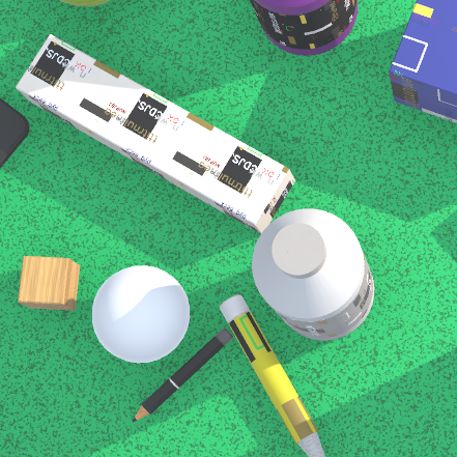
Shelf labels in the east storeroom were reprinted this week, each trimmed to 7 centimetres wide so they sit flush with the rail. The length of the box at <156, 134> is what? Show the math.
Depth ~ 102.0 cm
Opposite edges: (32, 62), (280, 204)
Size in the image = sqrt((280 - 32)**2 + (204 - 62)**2) = 286 px
Focal length ~ 1530 px
Actual size = depth * size in the image / focal length = 102.0 * 286 / 1530 = 19.1 cm
